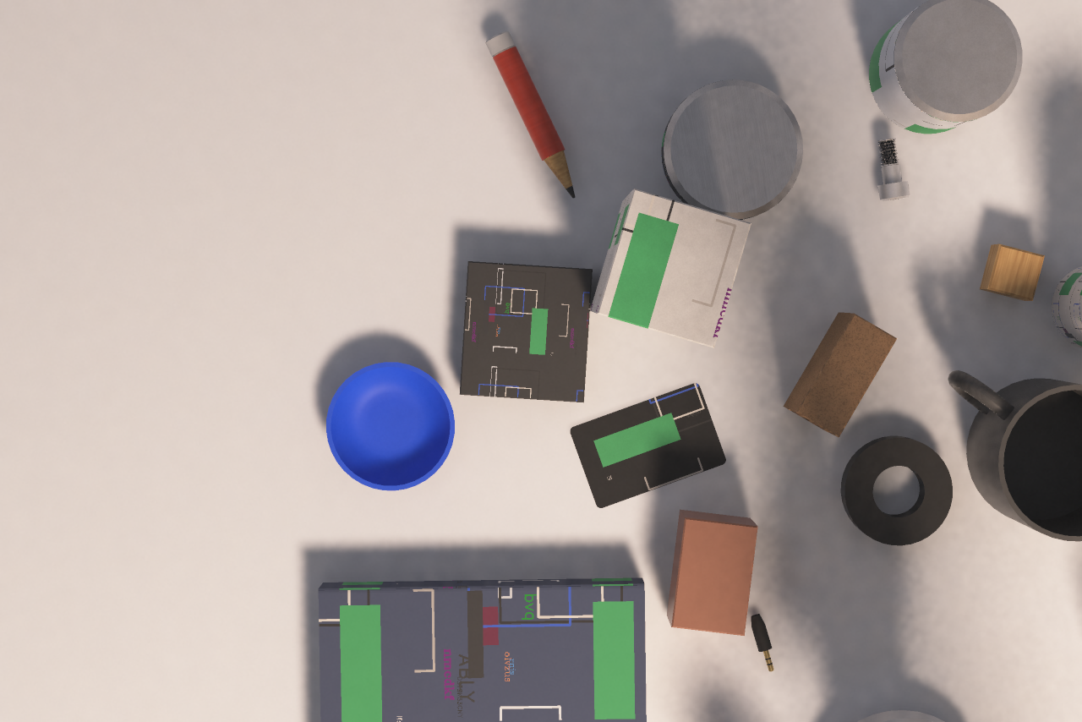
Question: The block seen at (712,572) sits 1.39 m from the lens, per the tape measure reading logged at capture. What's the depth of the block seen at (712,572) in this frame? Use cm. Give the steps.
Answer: Depth = 139.0 cm (from the question)
Answer: 139.0 cm
